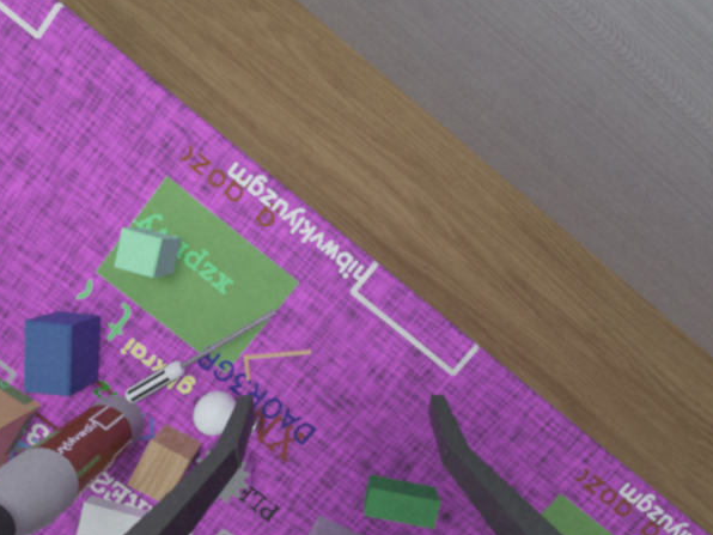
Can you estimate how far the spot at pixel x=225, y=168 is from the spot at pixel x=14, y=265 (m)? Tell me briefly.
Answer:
Around 0.181 meters, point to point.
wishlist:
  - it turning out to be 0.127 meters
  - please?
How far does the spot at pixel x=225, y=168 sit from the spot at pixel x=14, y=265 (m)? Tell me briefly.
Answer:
Estimated: 0.181 meters.
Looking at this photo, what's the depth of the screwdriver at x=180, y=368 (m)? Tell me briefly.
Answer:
Close to 0.246 meters.
